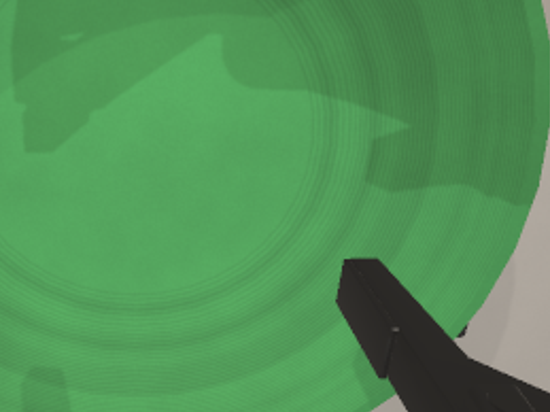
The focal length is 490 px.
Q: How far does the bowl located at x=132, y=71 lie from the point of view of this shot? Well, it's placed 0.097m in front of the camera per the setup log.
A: It's 0.097m, as stated.
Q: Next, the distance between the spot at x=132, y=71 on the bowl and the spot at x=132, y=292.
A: It comes to 0.055m.
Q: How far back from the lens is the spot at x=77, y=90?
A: The depth is 0.096m.
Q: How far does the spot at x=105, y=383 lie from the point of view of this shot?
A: It's 0.118m away.
